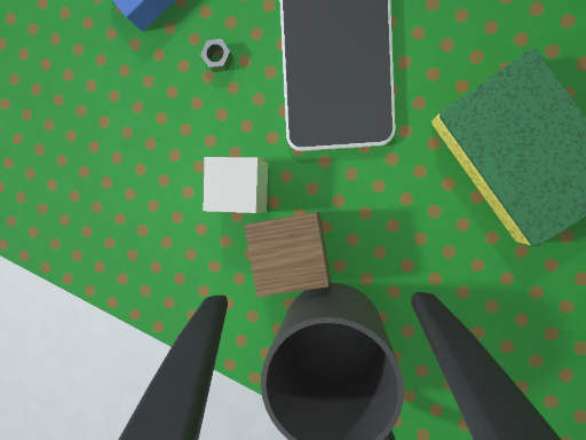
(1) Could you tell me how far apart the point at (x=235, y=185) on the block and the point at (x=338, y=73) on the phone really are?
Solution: approx. 10.7 centimeters
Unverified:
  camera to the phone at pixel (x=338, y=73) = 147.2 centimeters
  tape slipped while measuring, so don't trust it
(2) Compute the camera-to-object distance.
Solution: approx. 25 centimeters
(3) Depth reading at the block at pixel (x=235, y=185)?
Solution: approx. 23.4 centimeters
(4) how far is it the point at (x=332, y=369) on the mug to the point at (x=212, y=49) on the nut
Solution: approx. 25.4 centimeters
